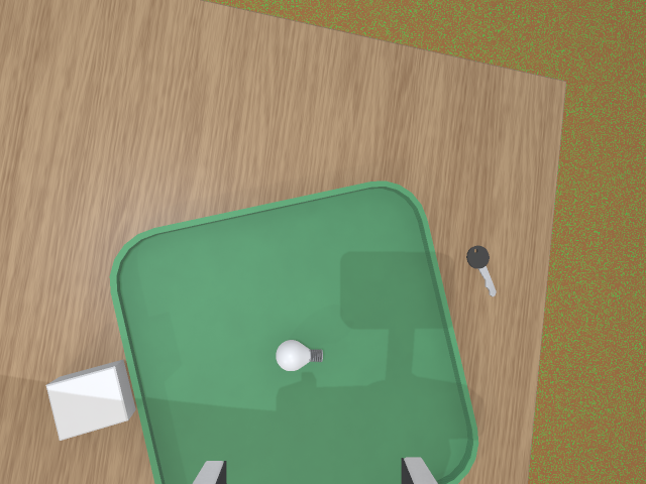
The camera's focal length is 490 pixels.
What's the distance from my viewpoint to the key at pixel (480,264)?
About 487 mm.
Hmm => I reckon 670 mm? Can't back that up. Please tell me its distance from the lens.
About 487 mm.
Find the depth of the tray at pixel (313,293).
About 455 mm.
